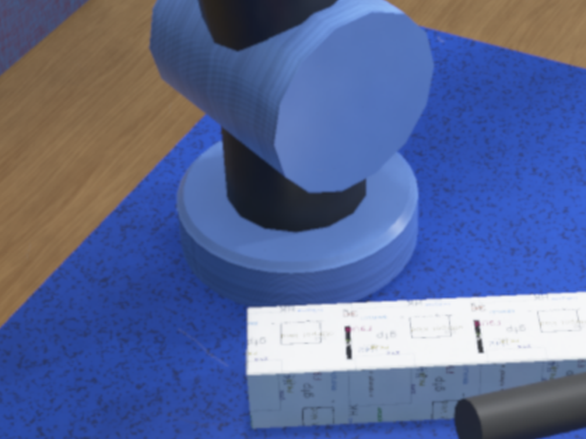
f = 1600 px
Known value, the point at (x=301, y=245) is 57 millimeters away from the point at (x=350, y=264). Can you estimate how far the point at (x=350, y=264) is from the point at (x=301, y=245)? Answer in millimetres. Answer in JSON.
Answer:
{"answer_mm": 57}
